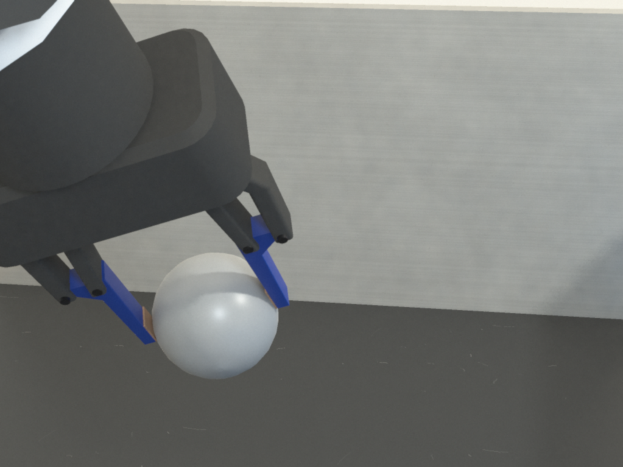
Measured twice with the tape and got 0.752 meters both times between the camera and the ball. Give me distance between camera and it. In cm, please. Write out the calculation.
Depth ≈ 75.2 cm (your figure)
There's nothing to calculate: the depth is 75.2 cm.
